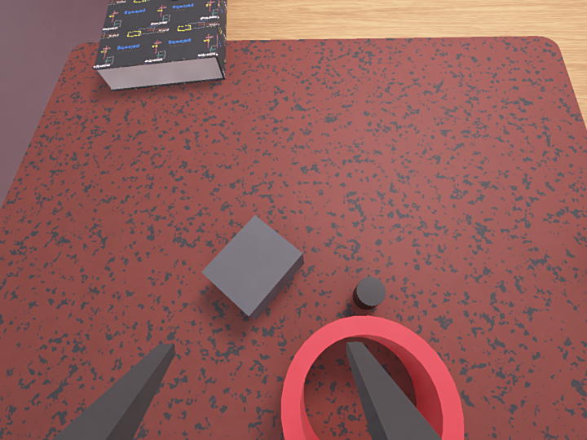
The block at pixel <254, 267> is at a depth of 22.3 cm.
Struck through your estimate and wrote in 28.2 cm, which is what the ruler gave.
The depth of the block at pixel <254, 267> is 28.2 cm.
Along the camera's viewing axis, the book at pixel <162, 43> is 39.9 cm out.
